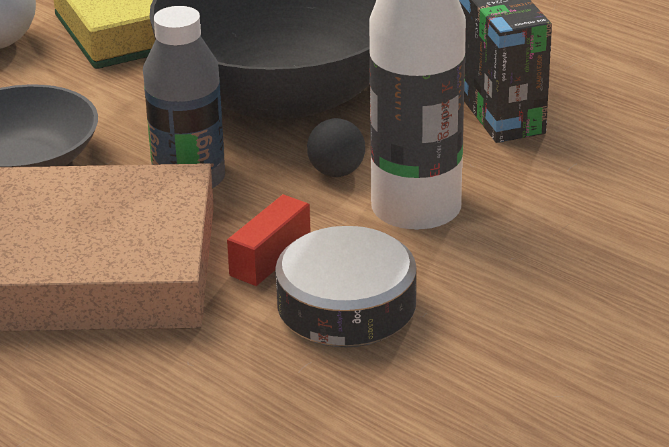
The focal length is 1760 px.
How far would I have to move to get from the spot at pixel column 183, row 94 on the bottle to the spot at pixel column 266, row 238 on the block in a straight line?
around 12.1cm
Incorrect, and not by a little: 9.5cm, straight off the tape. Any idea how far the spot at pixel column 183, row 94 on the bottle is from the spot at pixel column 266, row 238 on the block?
9.5cm
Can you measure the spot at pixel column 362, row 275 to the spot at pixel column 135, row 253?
around 11cm
